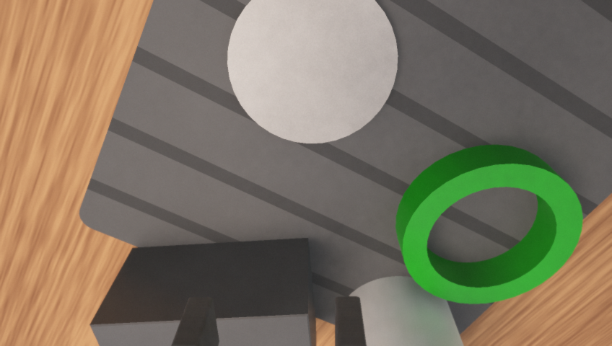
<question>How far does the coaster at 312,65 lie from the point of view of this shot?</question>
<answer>0.226 m</answer>
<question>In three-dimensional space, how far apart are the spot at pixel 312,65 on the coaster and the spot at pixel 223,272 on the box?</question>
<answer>0.134 m</answer>
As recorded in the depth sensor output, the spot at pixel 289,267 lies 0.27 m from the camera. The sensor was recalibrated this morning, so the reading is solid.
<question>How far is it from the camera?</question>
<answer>0.27 m</answer>
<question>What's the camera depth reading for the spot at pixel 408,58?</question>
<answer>0.234 m</answer>
